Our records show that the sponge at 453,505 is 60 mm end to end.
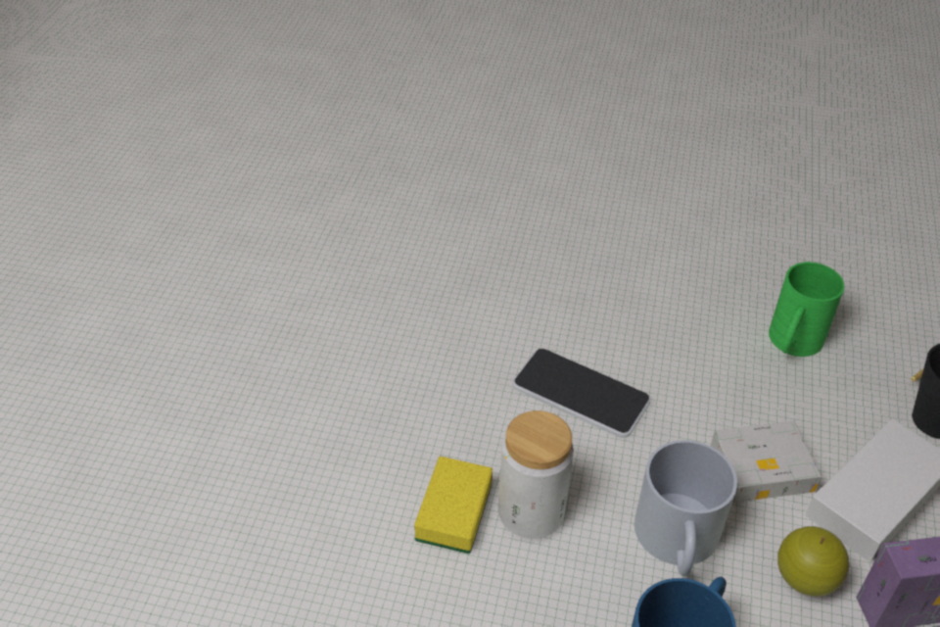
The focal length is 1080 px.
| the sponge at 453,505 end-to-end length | 60 mm |
